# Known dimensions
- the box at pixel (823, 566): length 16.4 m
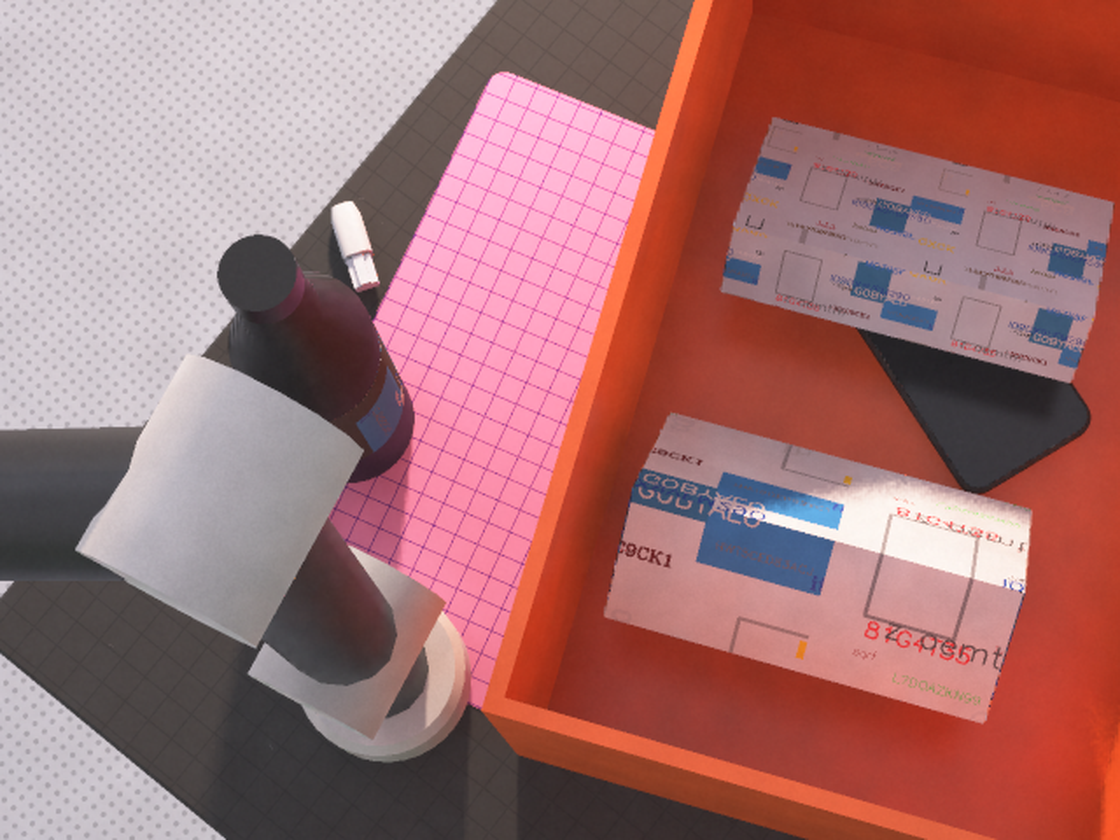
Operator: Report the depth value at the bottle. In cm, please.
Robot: About 92.4 centimetres.
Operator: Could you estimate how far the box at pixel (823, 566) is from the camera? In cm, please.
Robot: About 96 centimetres.
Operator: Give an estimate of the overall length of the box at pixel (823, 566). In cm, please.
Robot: I think there's been a mix-up: it looks like 16.4 centimetres, not 16.4 m.
